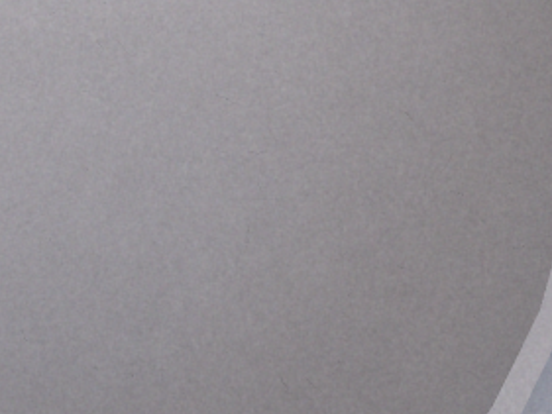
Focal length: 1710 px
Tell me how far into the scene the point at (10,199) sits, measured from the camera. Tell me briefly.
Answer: Estimated at 23.8 cm.
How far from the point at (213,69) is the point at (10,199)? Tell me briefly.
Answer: Estimated: 3.4 cm.
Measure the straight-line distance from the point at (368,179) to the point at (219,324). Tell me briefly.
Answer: I'd say 2.8 cm.
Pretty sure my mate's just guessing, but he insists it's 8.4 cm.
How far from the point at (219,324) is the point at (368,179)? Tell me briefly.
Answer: My estimate is 2.8 cm.
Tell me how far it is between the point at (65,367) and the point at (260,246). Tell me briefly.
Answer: I get 3.1 cm.
